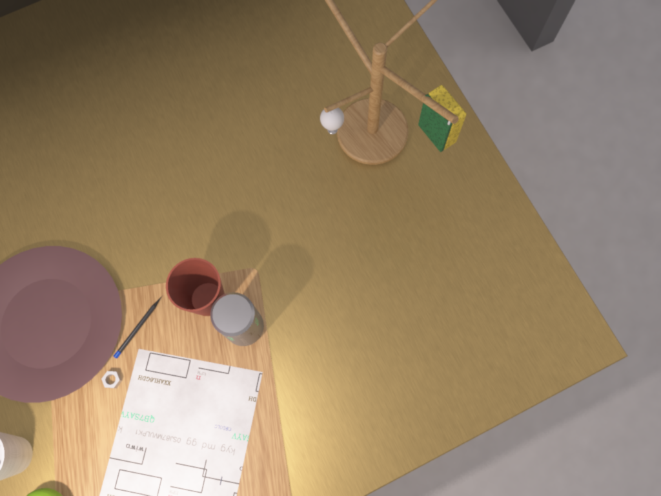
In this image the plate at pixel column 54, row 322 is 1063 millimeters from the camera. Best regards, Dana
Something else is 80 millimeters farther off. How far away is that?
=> 1143 millimeters.
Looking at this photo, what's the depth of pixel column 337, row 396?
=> Roughly 1025 millimeters.
